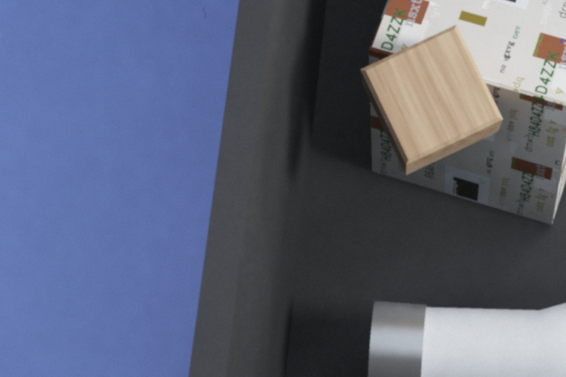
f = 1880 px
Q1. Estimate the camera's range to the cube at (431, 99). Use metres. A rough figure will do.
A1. Around 0.56 m.

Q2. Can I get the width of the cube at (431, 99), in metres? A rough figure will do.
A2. I'd estimate 0.03 m.

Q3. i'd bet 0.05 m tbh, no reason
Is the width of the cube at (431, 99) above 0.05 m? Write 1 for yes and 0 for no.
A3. 0

